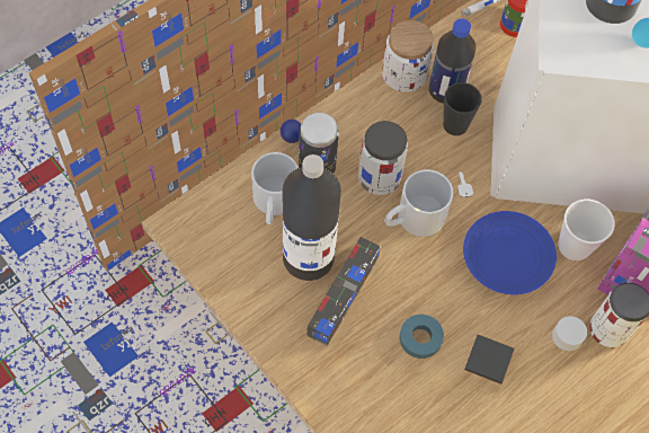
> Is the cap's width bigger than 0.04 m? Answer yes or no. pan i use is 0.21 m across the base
yes
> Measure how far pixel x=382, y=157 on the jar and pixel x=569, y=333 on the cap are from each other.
0.42 m
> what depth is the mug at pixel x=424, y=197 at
1.79 m
